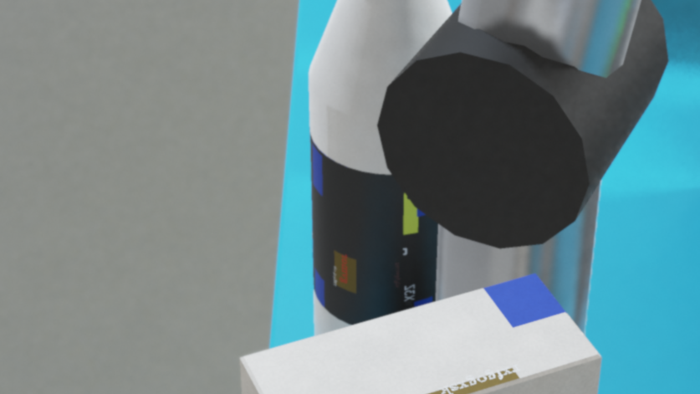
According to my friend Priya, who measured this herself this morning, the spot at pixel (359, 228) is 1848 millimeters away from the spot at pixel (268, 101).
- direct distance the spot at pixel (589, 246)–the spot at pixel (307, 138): 305 millimeters
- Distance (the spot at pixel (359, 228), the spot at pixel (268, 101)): 1848 millimeters
